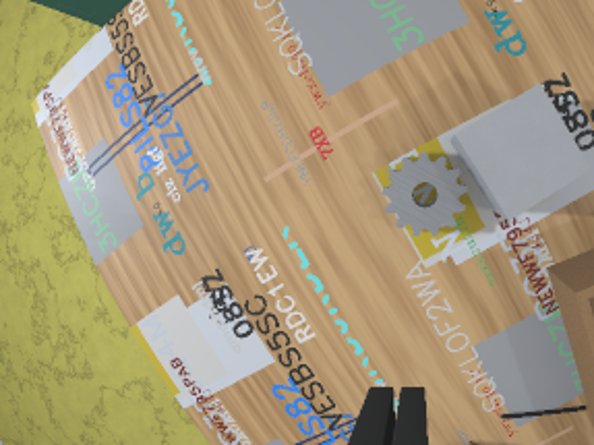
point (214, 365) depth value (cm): 29.1
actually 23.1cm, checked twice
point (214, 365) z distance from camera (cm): 23.1
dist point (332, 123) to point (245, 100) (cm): 4.4
